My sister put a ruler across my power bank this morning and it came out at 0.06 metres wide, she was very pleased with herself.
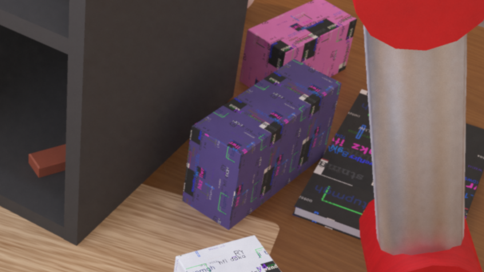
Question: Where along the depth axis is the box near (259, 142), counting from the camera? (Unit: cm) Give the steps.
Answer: Real size ~ 20.1 cm
Endpoints: (182, 199), (335, 80)
Size in pixels = sqrt((335 - 182)**2 + (199 - 80)**2) = 194 px
Focal length ~ 1030 px
Distance = focal length * real size / size in pixels = 1030 * 20.1 / 194 = 106.7 cm
